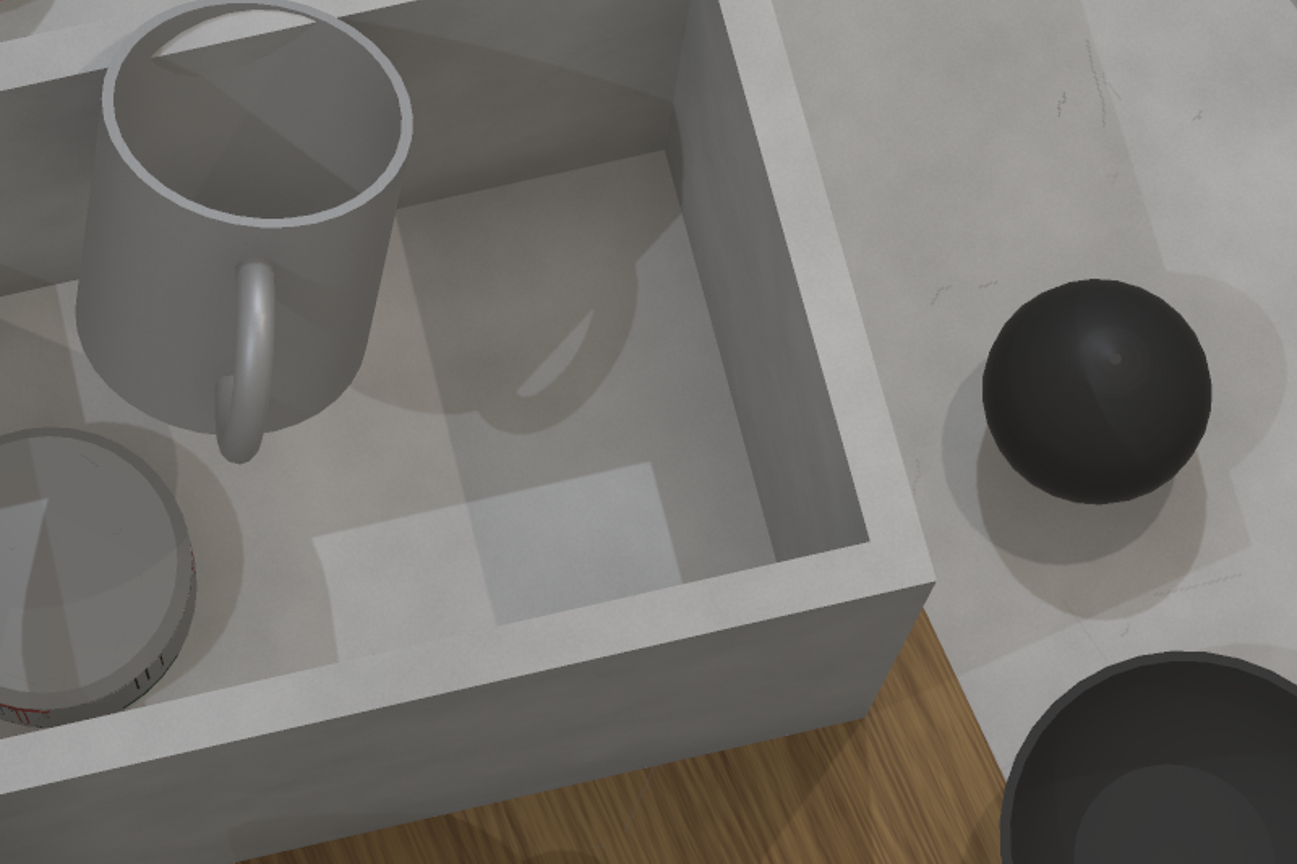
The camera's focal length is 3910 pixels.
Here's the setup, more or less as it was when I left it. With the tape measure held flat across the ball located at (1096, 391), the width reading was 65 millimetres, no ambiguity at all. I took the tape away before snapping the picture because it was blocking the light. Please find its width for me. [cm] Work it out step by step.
True span = 6.5 cm, as given
No estimate is needed, so the answer is 6.5 cm.
